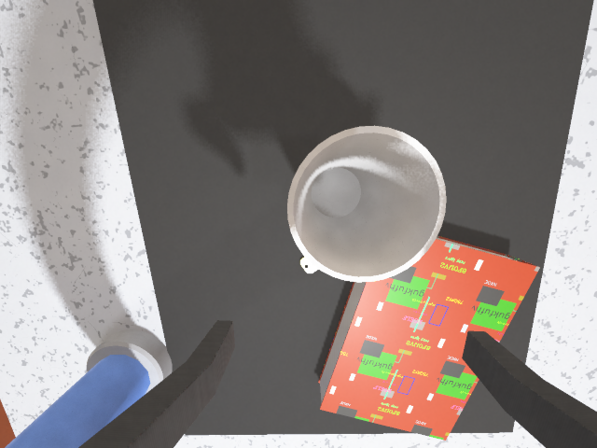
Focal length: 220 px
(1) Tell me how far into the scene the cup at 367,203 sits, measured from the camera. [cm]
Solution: ~19.7 centimetres
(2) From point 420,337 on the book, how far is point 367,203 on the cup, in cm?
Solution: ~14.1 centimetres
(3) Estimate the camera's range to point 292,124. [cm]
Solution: ~20.8 centimetres
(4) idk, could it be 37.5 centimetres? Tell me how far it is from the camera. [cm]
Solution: ~20.8 centimetres
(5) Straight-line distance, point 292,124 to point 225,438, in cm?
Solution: ~40 centimetres
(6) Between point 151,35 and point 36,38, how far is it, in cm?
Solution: ~10.9 centimetres
